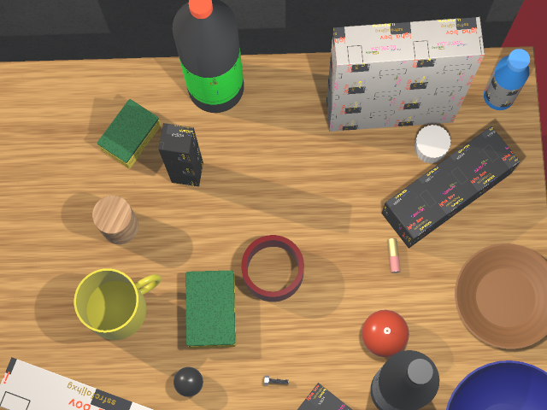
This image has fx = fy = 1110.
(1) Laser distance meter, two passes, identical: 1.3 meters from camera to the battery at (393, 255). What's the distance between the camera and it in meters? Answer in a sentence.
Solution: The camera is 1.3 meters from the battery at (393, 255).
